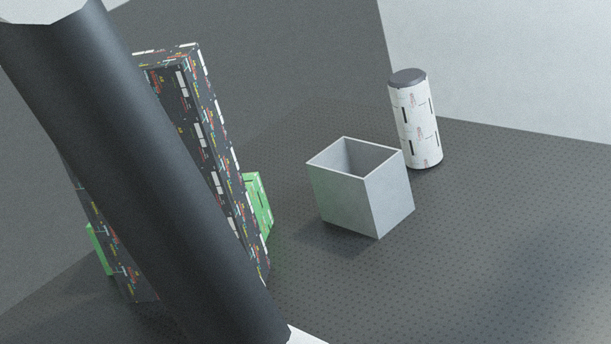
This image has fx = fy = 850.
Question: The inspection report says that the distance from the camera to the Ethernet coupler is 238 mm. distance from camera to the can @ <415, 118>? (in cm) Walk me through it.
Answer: True size: about 14.0 cm
Edge pixels: (405, 69), (425, 169)
Apparent size = sqrt((425 - 405)^2 + (169 - 69)^2) = 102 px
Depth = focal length * true size / apparent size = 850 * 14.0 / 102 = 116.7 cm
